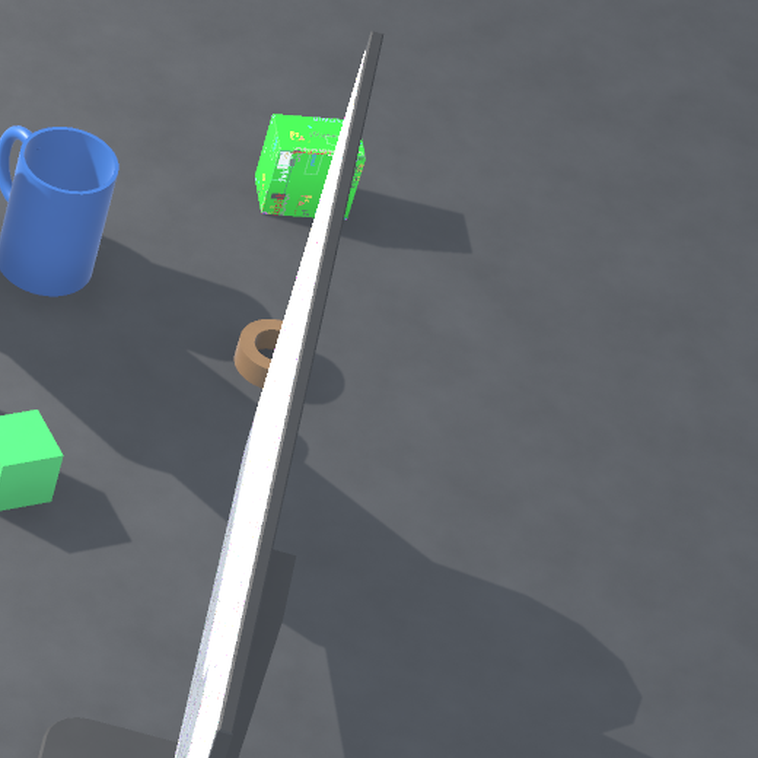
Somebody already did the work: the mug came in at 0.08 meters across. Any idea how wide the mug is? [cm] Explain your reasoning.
Physical size = 8.0 cm (given)
So the width is 8.0 cm.
